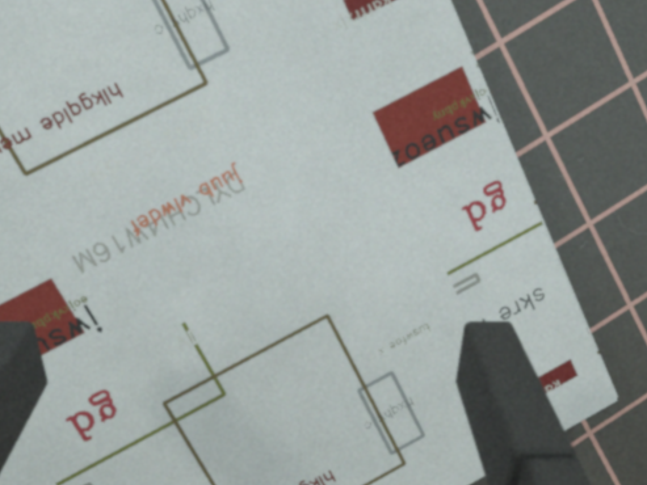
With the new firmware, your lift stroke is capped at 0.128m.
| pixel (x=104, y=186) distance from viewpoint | 0.139m |
